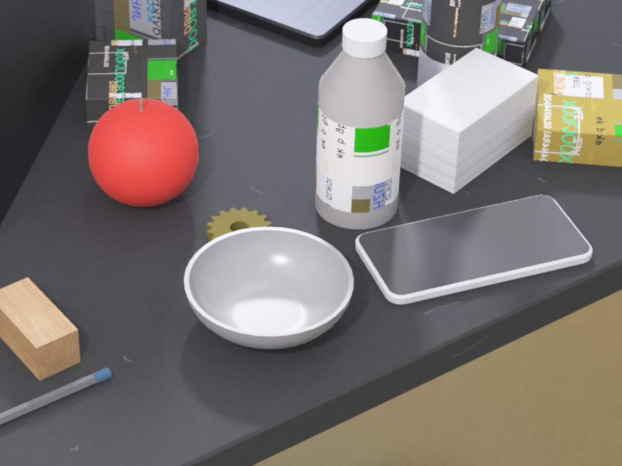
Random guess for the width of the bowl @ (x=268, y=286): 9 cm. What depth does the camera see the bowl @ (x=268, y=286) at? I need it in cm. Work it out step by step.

Actual span ~ 11.2 cm
Edge pixels: (185, 288), (352, 288)
Span in pixels = 352 - 185 = 167 px
Focal length ~ 1800 px
Distance = focal length * actual span / span in pixels = 1800 * 11.2 / 167 = 120.7 cm
